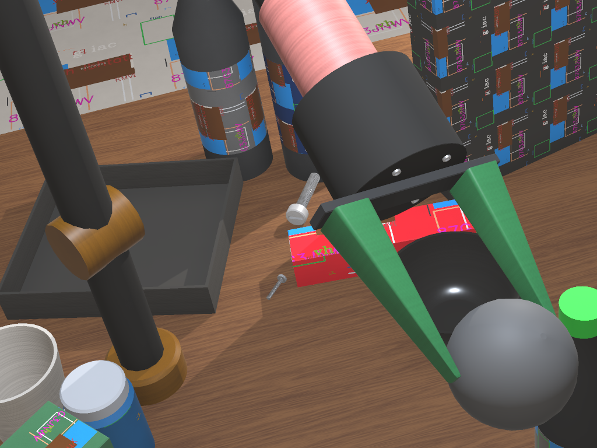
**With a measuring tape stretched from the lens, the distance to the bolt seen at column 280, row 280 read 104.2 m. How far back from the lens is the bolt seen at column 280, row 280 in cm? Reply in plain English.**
About 104.2 cm, going by the photo. Is 104.2 m a typo?

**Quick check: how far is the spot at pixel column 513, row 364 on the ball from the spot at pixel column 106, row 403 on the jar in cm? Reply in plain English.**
My estimate is 43 cm.

